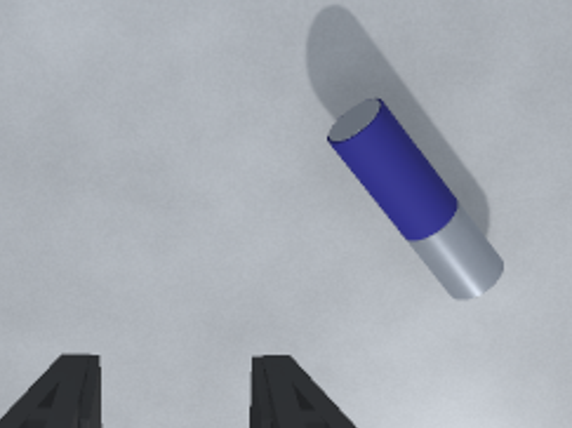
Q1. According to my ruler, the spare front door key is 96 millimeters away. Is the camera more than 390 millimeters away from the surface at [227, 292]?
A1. no

